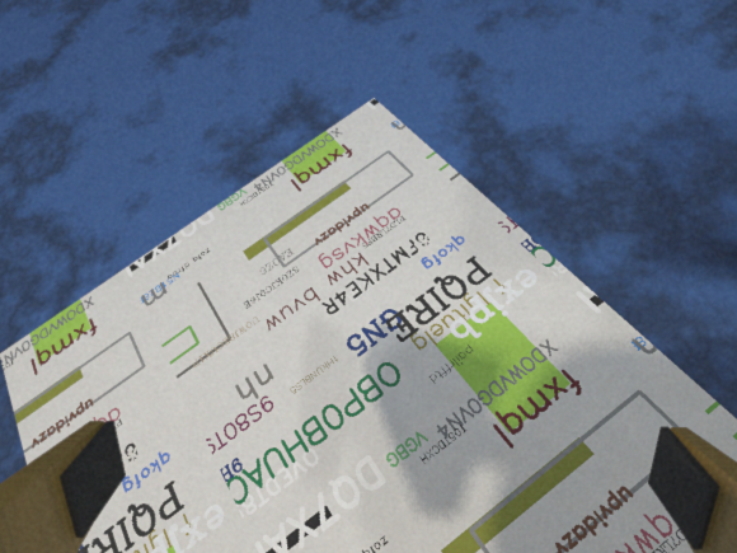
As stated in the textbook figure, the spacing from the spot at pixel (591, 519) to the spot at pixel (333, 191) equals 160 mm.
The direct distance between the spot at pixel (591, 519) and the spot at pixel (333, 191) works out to 160 mm.
